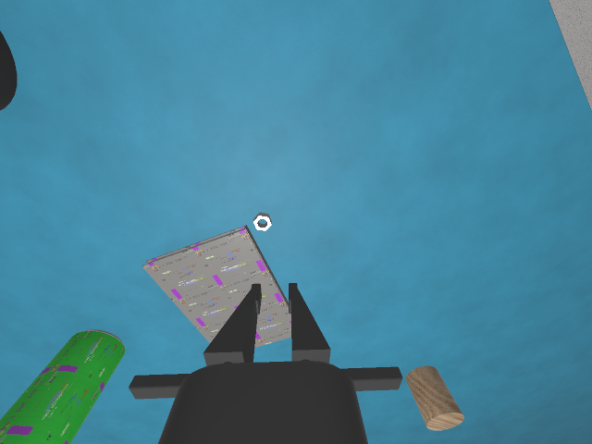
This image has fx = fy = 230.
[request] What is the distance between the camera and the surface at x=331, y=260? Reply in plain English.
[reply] The surface at x=331, y=260 has a depth from the camera of 27.4 cm.
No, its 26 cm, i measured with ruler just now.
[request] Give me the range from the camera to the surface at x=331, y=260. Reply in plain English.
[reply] The distance from the camera to the surface at x=331, y=260 is 26 cm.
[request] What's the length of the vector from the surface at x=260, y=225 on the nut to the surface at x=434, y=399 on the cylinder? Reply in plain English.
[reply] Measured point to point, the surface at x=260, y=225 on the nut and the surface at x=434, y=399 on the cylinder are 35.8 cm apart.
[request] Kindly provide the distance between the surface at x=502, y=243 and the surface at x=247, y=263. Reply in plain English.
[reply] The Euclidean distance from the surface at x=502, y=243 to the surface at x=247, y=263 measures 28.7 cm.
